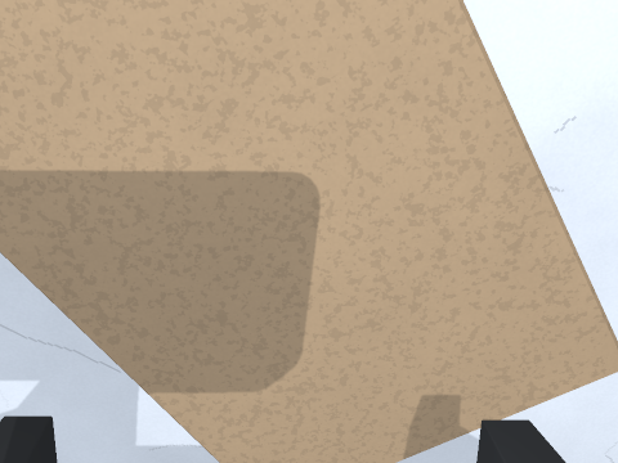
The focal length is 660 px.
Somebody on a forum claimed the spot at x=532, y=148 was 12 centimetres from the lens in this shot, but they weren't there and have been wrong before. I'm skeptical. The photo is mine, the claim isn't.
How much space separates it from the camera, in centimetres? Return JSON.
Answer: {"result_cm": 14.6}
